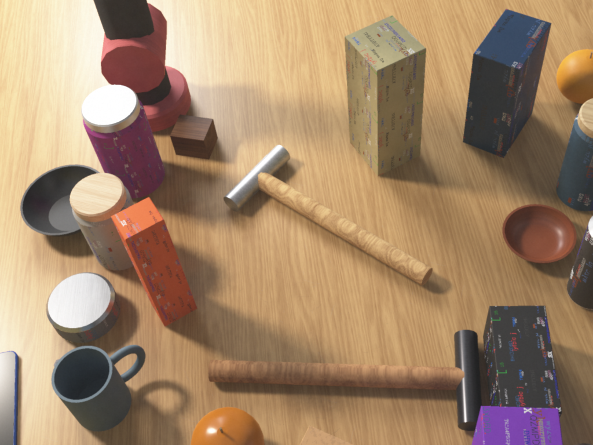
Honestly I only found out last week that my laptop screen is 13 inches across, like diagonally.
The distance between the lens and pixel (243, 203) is 41.9 inches.
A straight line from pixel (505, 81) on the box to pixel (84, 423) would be 25.2 inches long.
